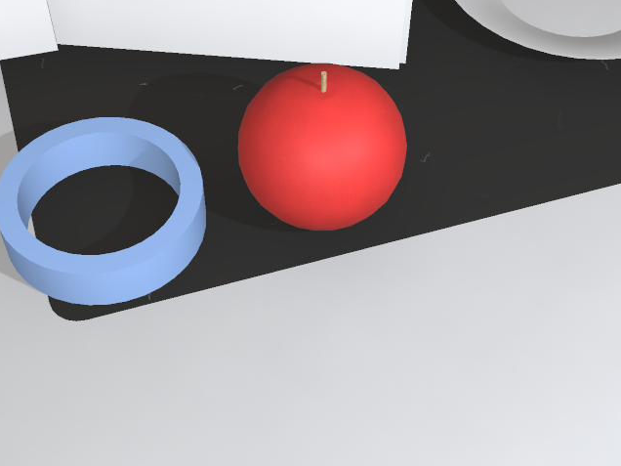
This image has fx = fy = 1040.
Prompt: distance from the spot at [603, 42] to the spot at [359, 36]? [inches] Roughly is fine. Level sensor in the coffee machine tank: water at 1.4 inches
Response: 5 inches

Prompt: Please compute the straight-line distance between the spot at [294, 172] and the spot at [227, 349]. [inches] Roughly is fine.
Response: 3 inches

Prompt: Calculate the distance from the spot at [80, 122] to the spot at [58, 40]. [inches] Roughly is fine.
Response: 4 inches

